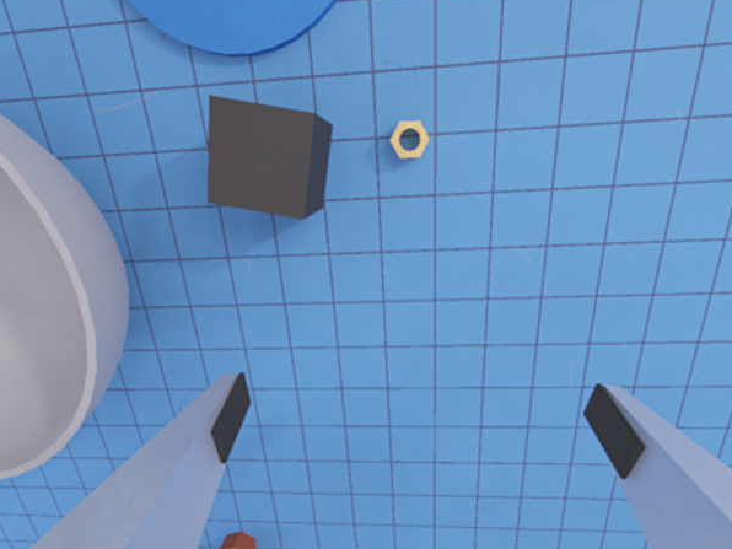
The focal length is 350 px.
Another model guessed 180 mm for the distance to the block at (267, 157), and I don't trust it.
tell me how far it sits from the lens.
About 116 mm
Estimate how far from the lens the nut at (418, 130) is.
About 135 mm
